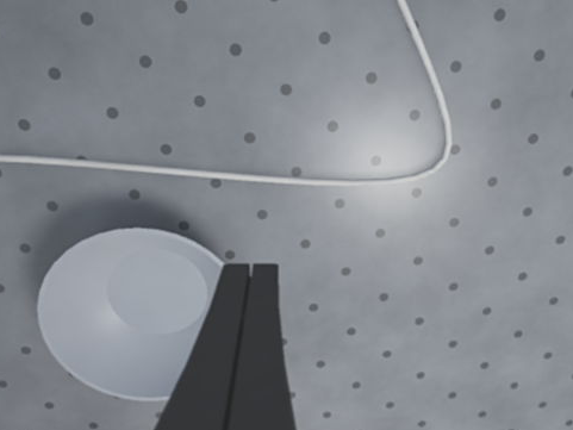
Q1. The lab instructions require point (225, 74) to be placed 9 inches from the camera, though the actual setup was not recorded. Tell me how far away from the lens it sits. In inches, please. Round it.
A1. 10 inches

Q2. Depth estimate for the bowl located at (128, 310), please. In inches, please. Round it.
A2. 12 inches

